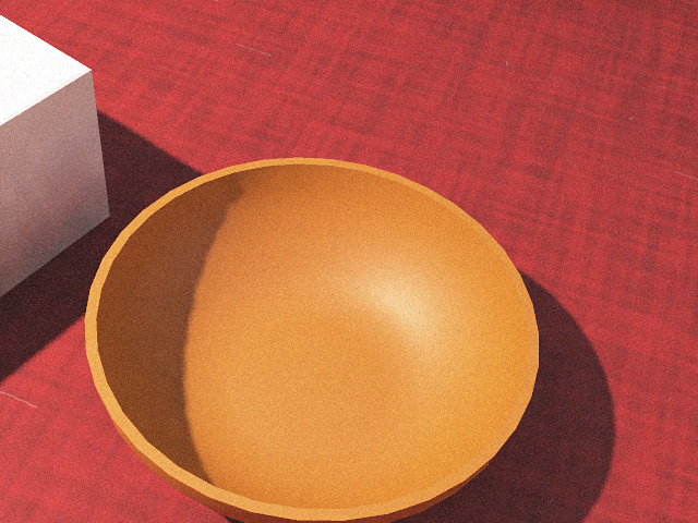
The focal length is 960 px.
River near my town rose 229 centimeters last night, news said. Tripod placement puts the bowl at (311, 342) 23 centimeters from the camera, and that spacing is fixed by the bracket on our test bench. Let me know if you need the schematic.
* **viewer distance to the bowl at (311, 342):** 23 centimeters
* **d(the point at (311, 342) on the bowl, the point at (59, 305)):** 6 centimeters
